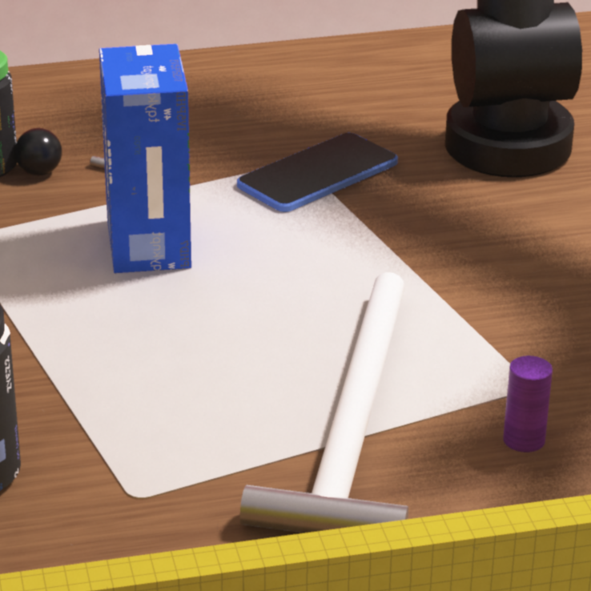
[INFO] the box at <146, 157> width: 7 centimetres
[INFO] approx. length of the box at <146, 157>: 18 centimetres
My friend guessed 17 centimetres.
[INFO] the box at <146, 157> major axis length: 18 centimetres
